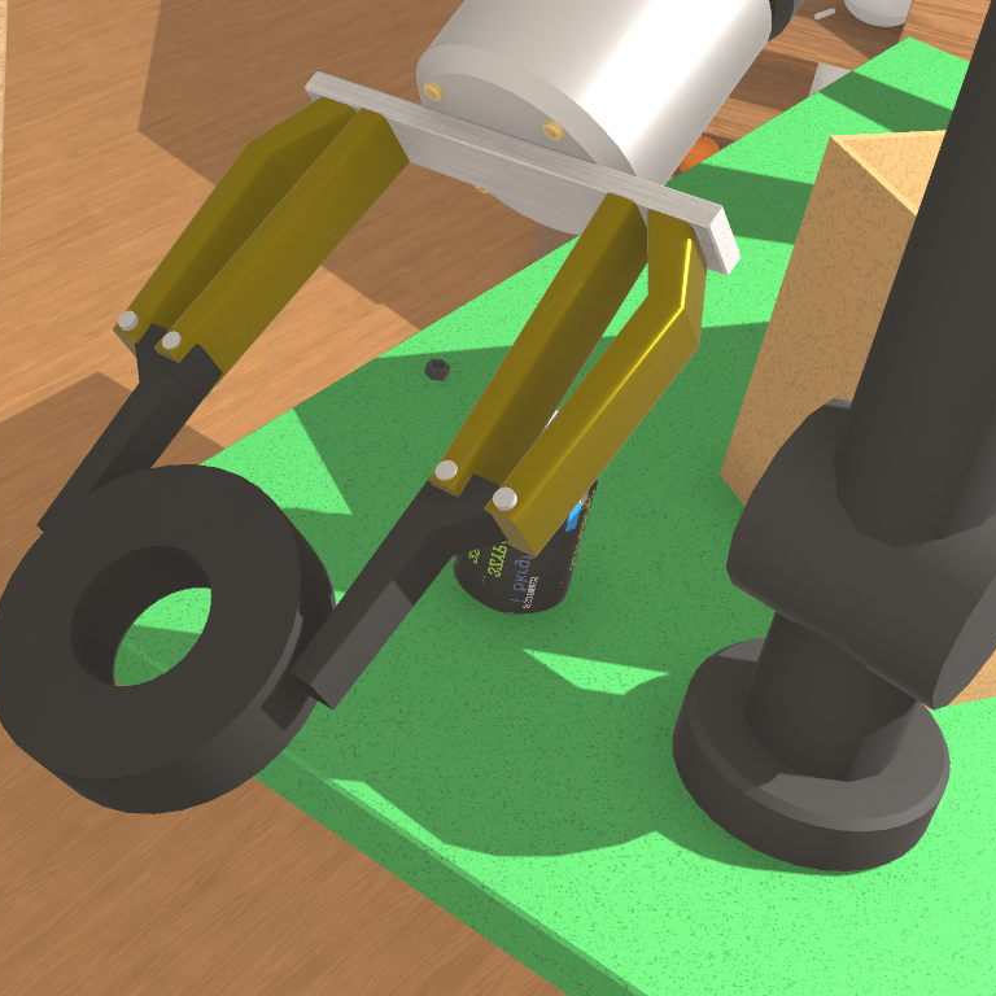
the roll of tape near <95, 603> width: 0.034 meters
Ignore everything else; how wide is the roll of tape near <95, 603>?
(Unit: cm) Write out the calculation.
True size = 3.4 cm (given)
There's nothing to calculate: the width is 3.4 cm.
